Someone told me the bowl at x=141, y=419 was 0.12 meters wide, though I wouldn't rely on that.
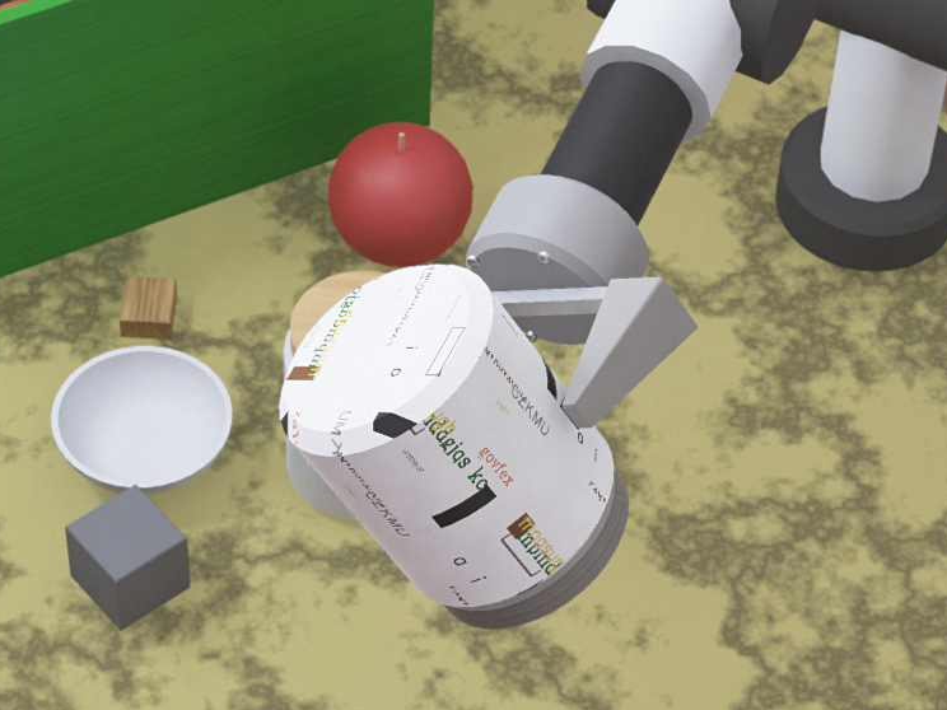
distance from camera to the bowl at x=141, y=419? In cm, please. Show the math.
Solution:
Physical size ≈ 8.4 cm
Edge pixels: (51, 420), (231, 420)
Size in the image = 231 − 51 = 180 px
Focal length ≈ 3290 px
Distance = focal length × physical size / size in the image = 3290 × 8.4 / 180 = 153.5 cm
